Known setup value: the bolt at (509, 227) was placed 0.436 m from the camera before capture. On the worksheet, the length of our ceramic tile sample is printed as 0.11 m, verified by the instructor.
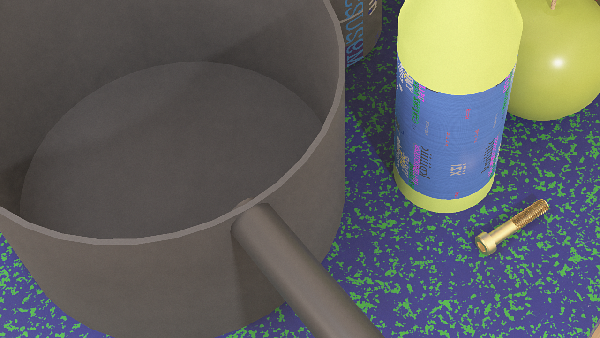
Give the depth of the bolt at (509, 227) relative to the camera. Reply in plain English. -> You said it's 0.436 m.
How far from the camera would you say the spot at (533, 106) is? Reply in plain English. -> Depth: 0.445 m.
